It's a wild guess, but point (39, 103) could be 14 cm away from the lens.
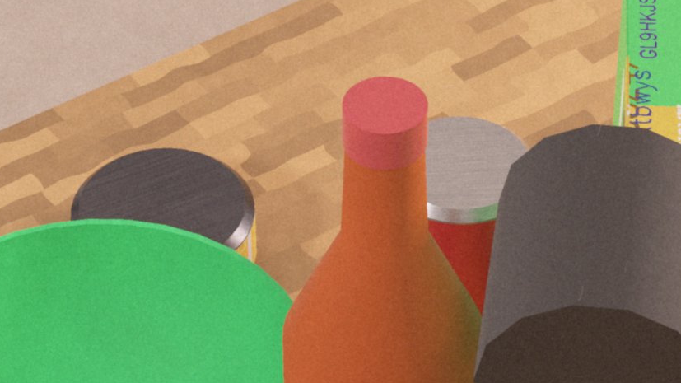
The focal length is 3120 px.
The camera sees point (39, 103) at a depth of 262 cm.
